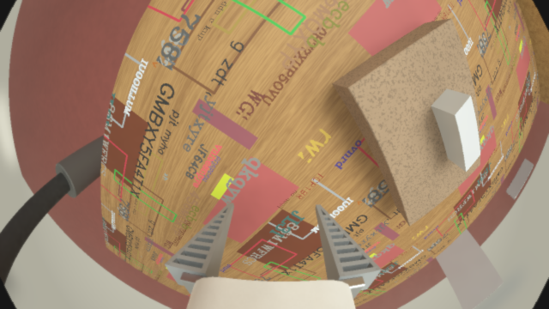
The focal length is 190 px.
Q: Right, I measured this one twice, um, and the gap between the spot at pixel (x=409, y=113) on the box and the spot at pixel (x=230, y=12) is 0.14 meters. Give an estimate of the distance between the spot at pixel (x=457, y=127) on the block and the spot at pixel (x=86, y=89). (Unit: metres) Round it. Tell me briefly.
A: I get 1.24 meters.
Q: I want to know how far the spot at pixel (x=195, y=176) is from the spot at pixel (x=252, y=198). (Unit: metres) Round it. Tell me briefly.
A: It comes to 0.06 meters.
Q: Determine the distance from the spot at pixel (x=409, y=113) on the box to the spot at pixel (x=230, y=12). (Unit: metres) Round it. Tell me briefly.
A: I'll go with the given 0.14 meters.
